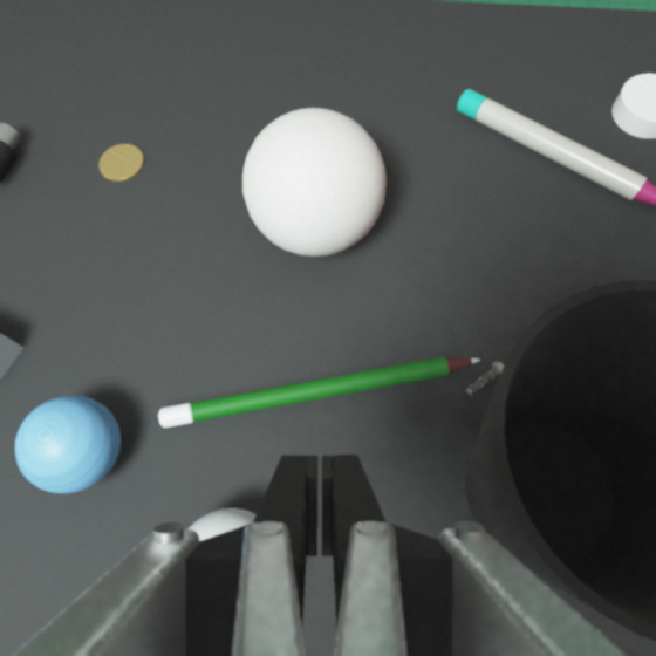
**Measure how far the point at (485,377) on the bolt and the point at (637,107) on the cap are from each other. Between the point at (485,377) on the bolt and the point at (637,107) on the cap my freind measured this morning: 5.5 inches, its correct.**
5.5 inches

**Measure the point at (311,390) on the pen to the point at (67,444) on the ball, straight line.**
3.1 inches

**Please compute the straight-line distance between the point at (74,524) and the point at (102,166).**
6 inches

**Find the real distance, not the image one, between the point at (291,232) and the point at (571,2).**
43.5 inches

